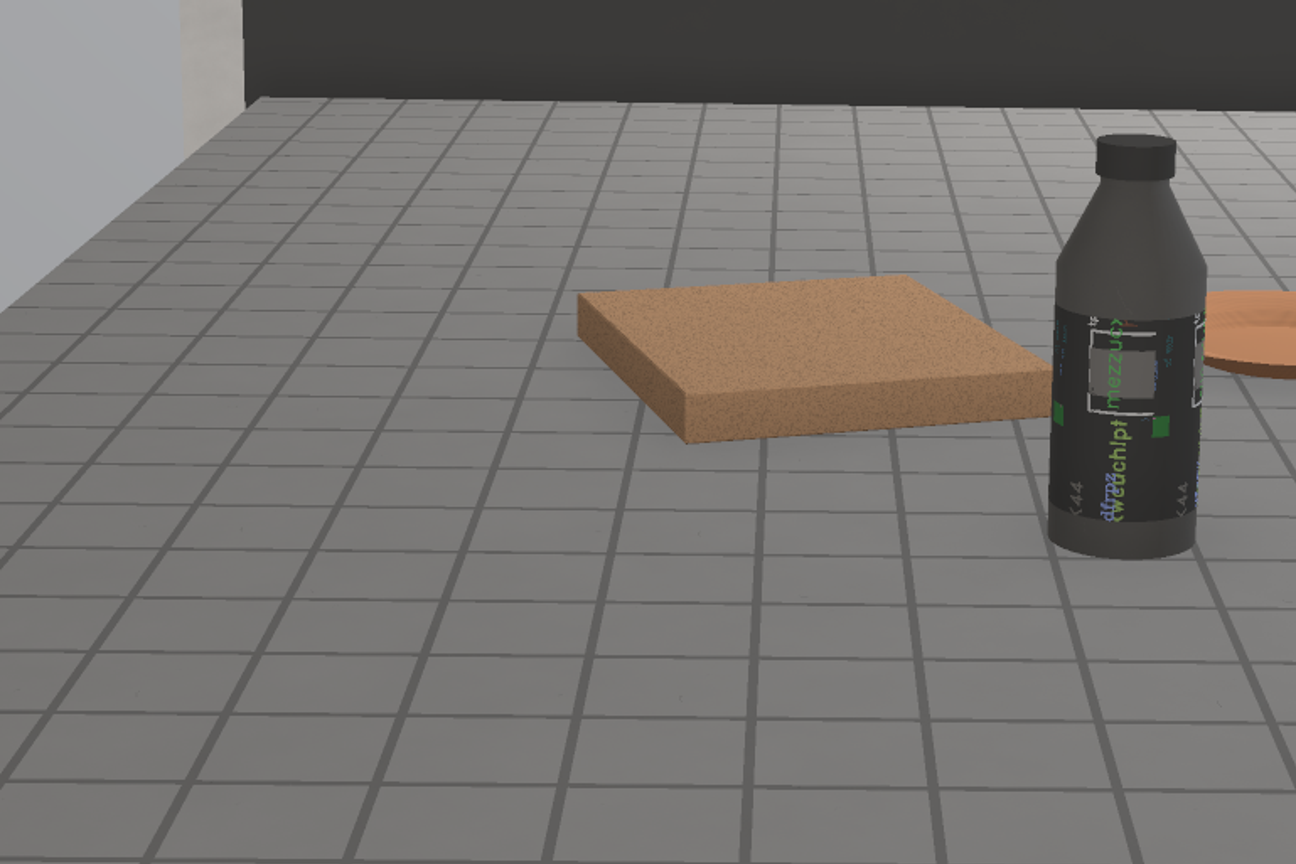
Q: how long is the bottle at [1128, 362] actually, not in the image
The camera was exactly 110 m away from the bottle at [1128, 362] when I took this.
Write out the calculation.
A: 110 m can't be right, so I'll go by the picture.
Distance from the camera ≈ 106.8 cm
Opposite edges: (1120, 558), (1137, 133)
Size in pixels = √((1137 - 1120)² + (558 - 133)²) = 425 px
Focal length ≈ 2840 px
Physical size = distance from the camera × size in pixels / focal length = 106.8 × 425 / 2840 = 16.0 cm
